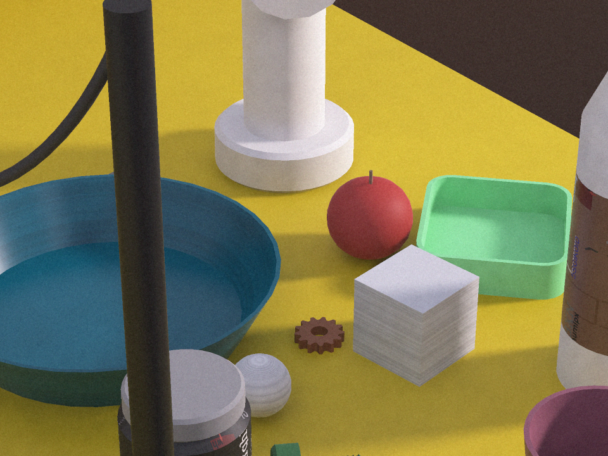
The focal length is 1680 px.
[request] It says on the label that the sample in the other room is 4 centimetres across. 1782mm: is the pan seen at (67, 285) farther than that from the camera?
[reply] no
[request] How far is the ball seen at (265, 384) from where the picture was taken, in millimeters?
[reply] That's 1031mm.
